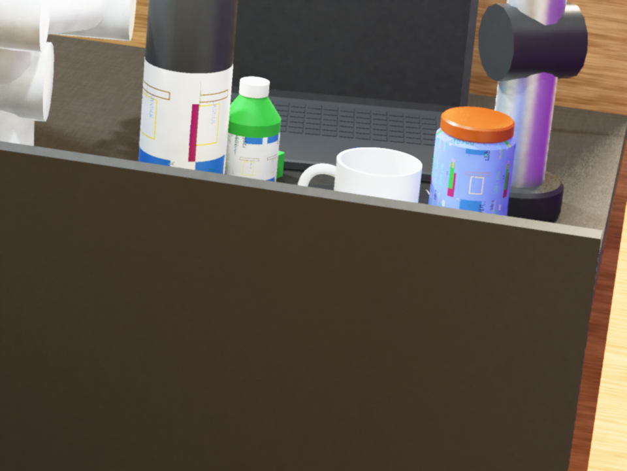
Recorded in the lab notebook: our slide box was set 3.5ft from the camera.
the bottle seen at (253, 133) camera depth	7ft
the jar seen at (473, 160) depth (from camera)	7ft
